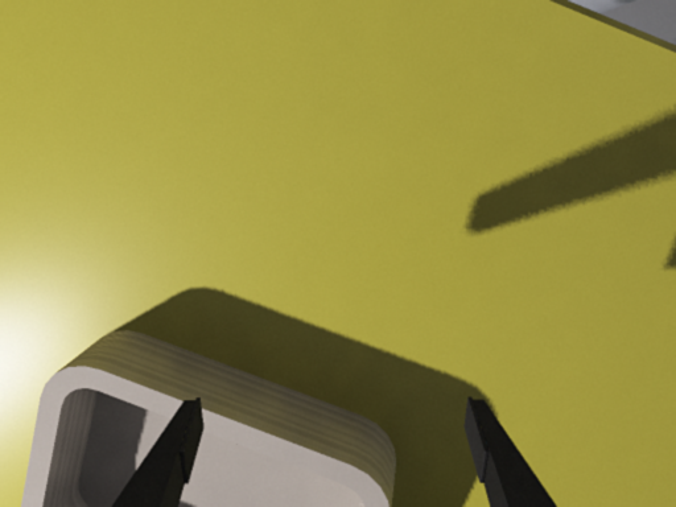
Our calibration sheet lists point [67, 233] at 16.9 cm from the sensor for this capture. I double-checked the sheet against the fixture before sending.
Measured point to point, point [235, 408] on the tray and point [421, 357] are 5.2 cm apart.
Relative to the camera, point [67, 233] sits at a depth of 16.9 cm.
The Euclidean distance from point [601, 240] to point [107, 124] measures 13.1 cm.
